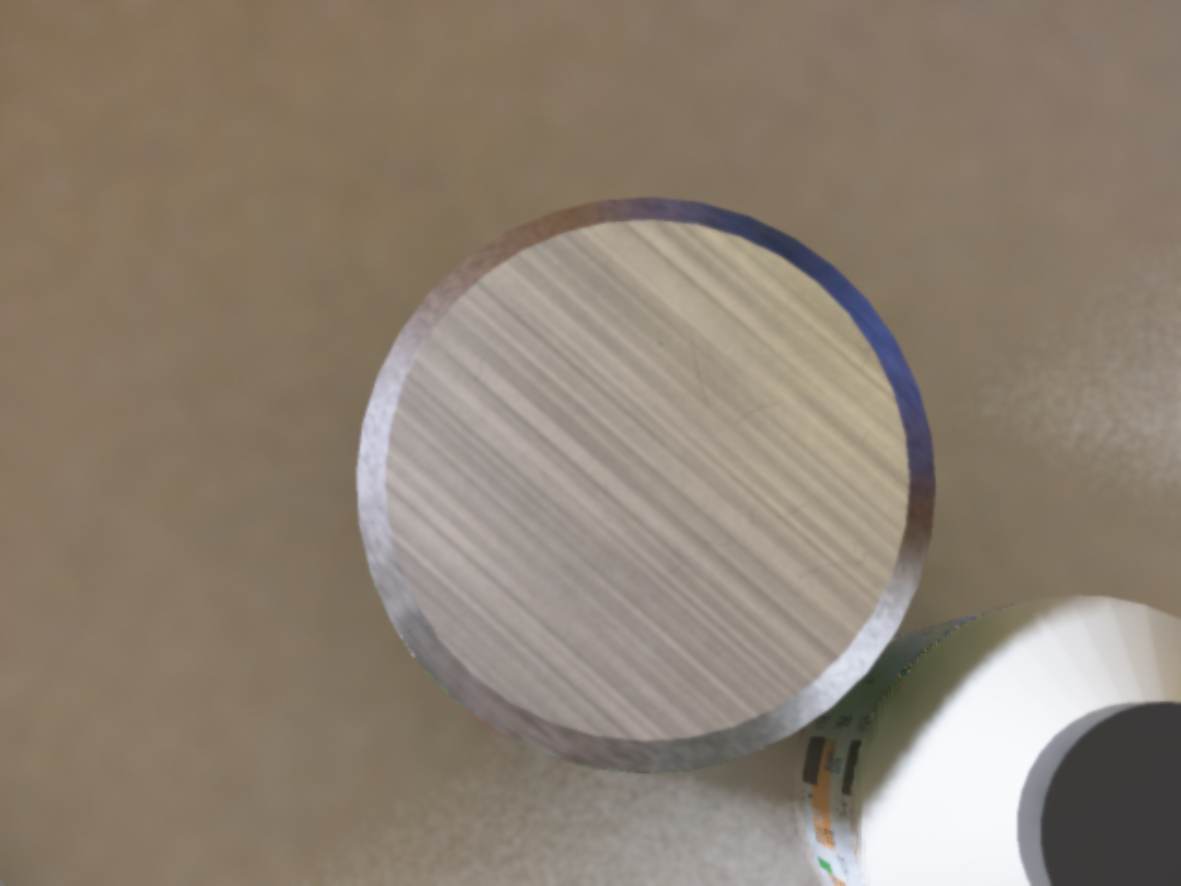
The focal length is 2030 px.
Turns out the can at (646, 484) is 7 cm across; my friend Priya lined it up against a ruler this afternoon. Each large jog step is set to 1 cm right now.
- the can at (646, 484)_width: 7 cm.
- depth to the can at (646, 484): 24 cm.
